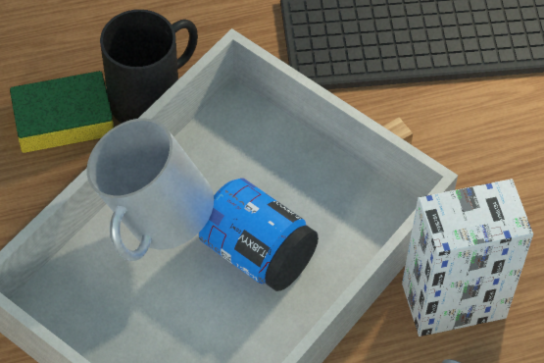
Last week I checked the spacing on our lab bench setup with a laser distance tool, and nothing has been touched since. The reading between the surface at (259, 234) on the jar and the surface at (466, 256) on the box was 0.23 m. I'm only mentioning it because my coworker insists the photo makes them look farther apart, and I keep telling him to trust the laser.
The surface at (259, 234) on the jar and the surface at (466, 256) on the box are 0.23 m apart.
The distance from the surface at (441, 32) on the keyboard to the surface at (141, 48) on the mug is 0.36 m.
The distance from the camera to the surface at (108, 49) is 1.67 m.
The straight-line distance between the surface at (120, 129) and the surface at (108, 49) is 0.17 m.
